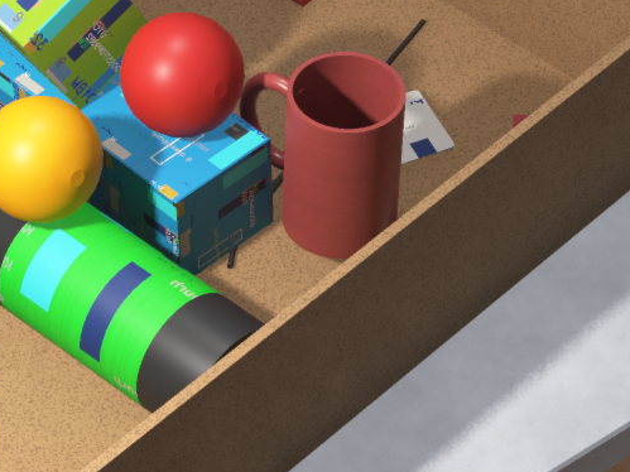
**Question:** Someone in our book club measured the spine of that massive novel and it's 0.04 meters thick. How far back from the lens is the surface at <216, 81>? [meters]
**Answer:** Approx. 1.99 meters

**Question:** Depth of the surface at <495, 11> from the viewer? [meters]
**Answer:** Approx. 2.18 meters

